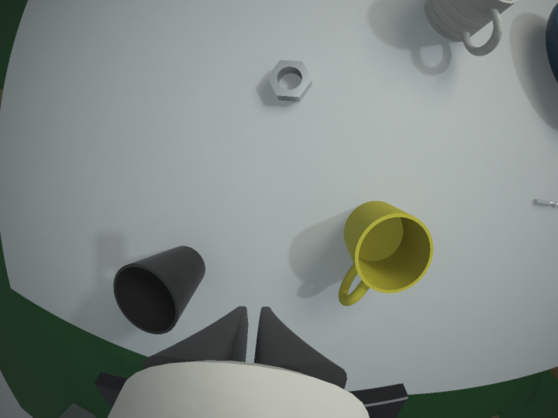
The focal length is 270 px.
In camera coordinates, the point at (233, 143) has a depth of 281 mm.
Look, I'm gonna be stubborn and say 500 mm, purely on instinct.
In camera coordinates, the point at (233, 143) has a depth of 281 mm.
